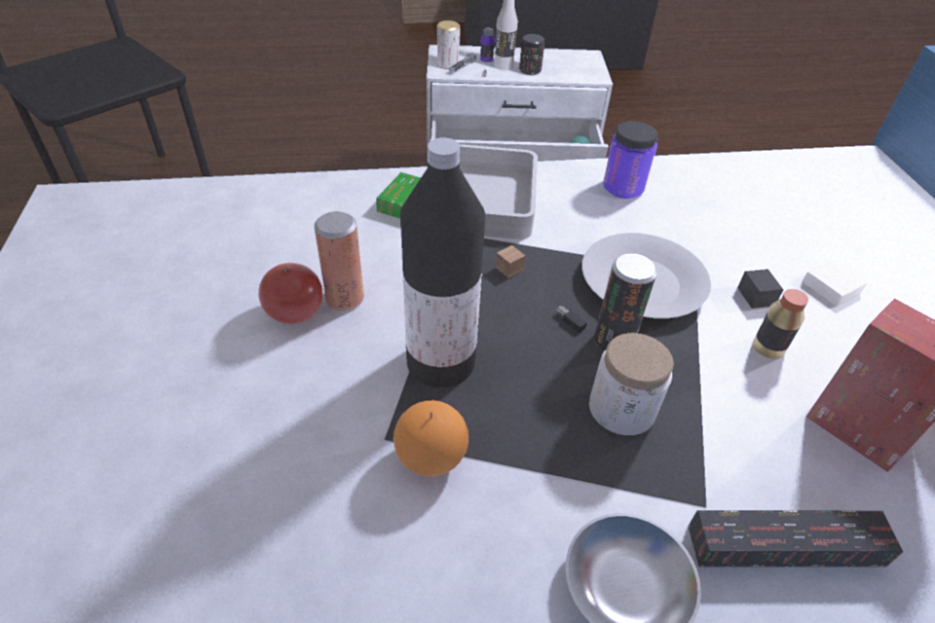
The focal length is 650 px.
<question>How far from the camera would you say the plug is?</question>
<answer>approx. 0.88 m</answer>
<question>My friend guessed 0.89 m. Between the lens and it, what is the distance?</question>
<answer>approx. 0.88 m</answer>
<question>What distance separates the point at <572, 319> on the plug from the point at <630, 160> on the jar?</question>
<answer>approx. 0.33 m</answer>
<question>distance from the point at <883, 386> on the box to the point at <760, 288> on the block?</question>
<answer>approx. 0.24 m</answer>
